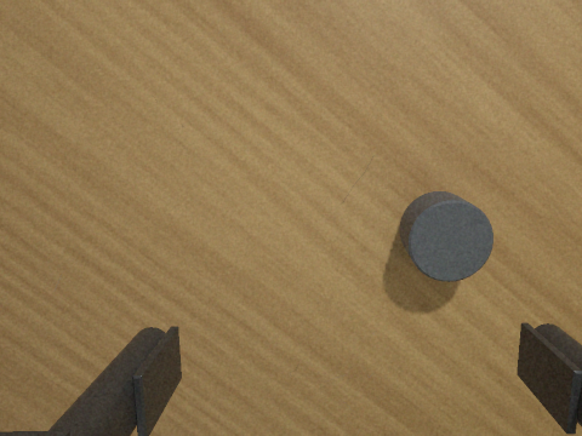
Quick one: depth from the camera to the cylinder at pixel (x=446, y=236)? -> About 8.2 in.
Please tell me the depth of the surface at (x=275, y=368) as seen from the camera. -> About 10.4 in.
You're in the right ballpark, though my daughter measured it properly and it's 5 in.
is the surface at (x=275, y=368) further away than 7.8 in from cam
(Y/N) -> N.
